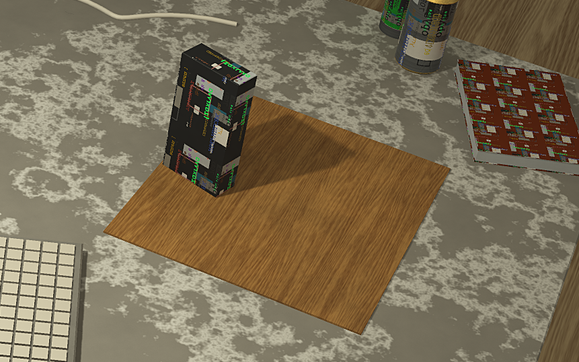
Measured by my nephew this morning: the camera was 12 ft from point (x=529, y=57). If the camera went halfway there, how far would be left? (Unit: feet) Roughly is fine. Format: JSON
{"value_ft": 6}
